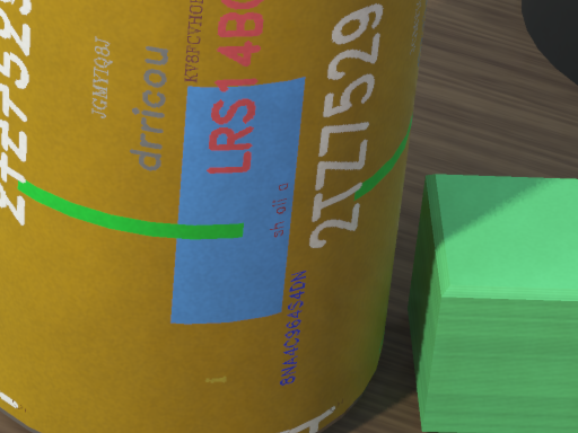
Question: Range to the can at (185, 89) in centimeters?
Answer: 44.9 centimeters

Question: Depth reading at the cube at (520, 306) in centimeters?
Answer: 49.5 centimeters

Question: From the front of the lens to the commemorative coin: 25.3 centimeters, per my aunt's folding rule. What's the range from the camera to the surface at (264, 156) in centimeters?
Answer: 45.9 centimeters

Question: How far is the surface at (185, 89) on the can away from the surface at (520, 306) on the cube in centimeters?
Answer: 7.8 centimeters

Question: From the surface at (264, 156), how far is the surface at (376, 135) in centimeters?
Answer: 2.2 centimeters

